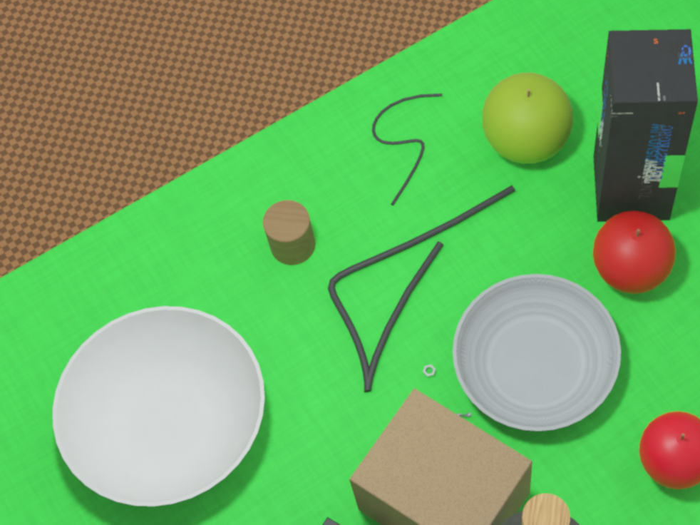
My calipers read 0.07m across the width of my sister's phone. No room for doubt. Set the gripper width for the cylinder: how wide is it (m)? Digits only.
0.04
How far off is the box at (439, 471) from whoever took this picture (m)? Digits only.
1.16
